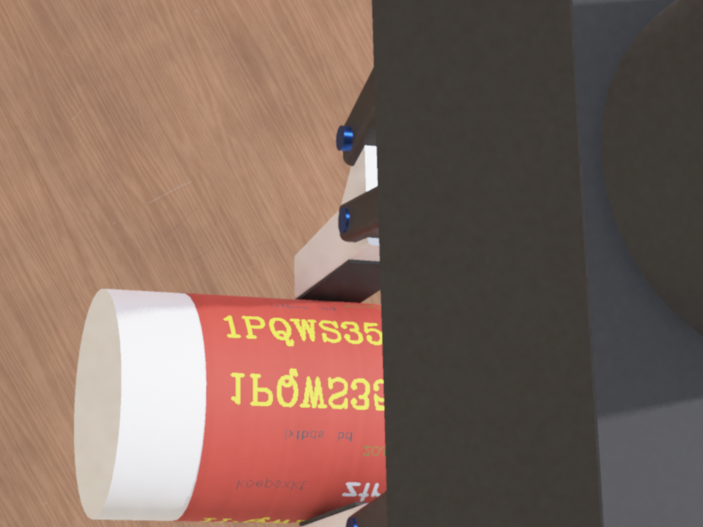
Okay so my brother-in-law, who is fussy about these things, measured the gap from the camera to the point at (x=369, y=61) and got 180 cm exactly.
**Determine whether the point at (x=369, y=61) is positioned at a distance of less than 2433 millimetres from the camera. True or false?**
true

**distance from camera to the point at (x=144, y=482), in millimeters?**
about 432 millimetres

